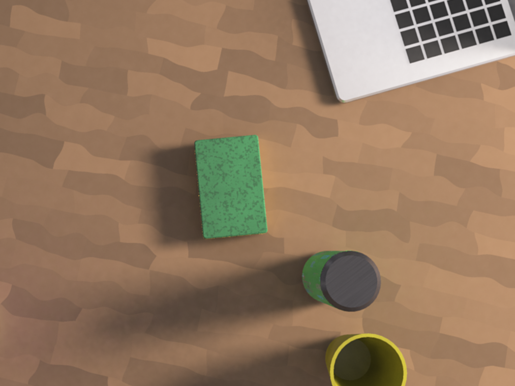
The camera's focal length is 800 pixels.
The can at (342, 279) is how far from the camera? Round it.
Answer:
70 cm
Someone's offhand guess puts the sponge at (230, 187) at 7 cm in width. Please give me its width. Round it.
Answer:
6 cm
